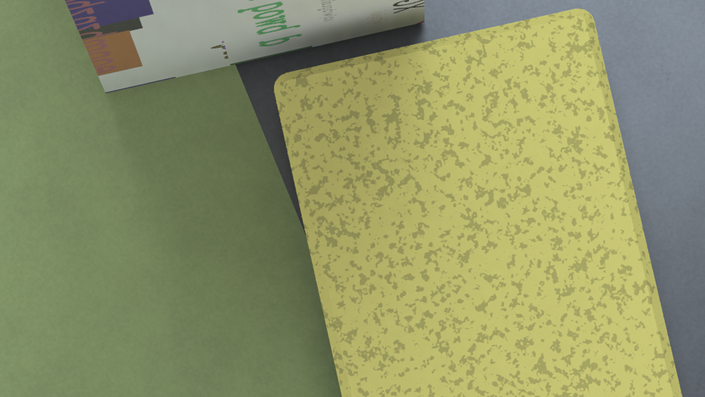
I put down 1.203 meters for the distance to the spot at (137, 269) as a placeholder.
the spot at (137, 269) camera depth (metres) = 0.968
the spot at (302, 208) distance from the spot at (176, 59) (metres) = 0.042
